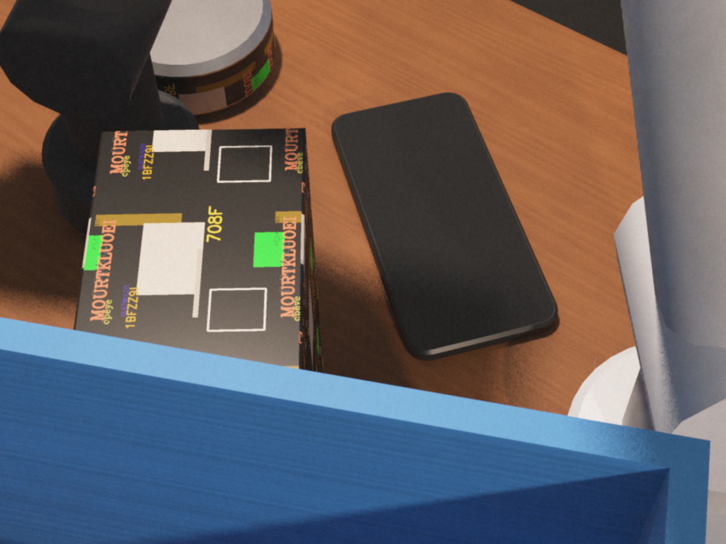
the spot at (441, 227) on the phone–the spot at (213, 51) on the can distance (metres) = 0.14
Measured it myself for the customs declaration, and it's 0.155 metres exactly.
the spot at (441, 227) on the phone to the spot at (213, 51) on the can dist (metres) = 0.155
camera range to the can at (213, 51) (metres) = 0.648
